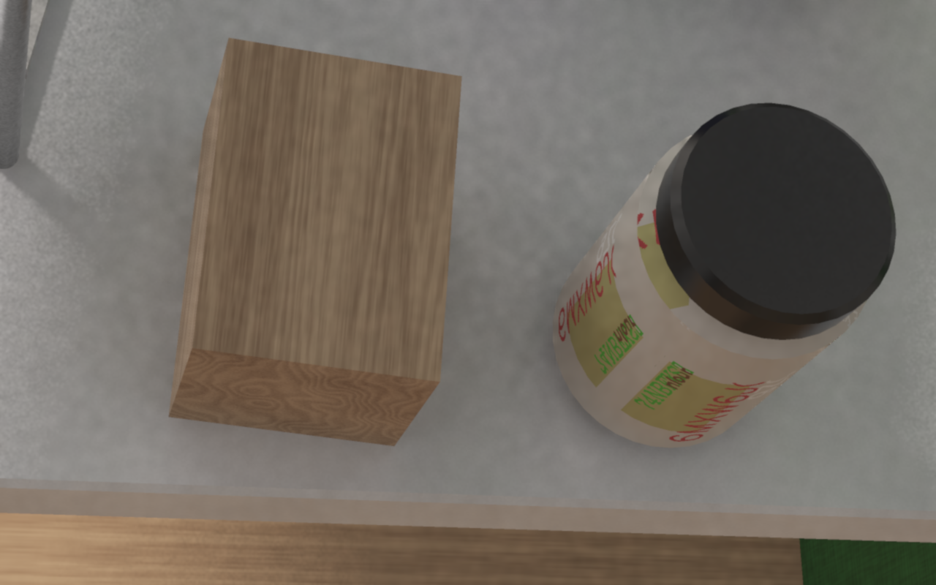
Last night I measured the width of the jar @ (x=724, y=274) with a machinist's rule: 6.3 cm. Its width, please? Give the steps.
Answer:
Physical span = 6.3 cm (from the question)
Answer: 6.3 cm
